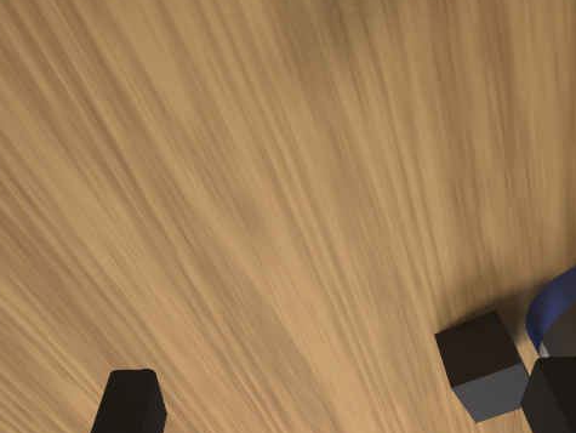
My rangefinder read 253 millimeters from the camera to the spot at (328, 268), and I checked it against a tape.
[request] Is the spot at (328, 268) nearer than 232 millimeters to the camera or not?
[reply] Nope
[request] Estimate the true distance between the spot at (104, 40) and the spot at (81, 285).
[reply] ~125 millimeters
